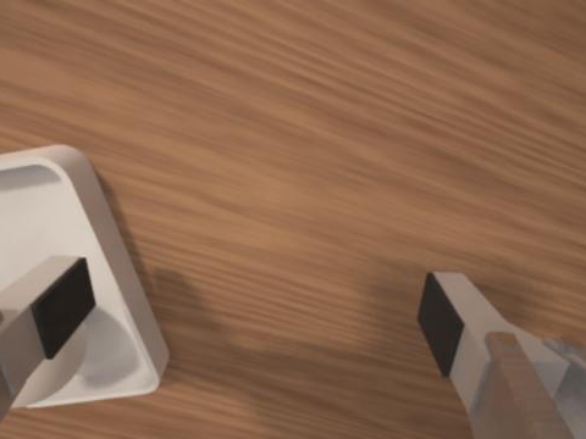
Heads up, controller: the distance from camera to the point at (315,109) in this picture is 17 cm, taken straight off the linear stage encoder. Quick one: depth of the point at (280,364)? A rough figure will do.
It's 24 cm away.
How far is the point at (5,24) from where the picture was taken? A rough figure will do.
15 cm from the camera.
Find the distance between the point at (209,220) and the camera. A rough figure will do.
Depth: 19 cm.
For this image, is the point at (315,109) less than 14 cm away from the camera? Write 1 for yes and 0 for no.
0
